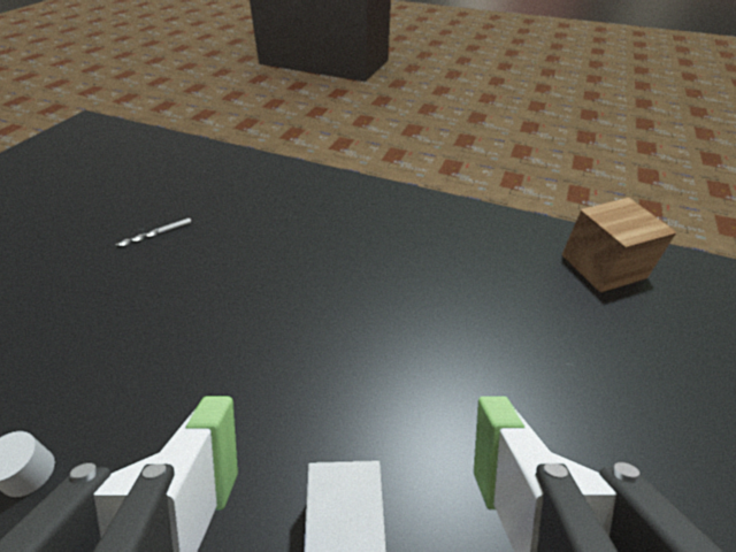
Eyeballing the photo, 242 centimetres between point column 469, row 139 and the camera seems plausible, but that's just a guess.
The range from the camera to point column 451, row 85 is 271.8 centimetres.
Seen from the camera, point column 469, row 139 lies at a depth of 223.1 centimetres.
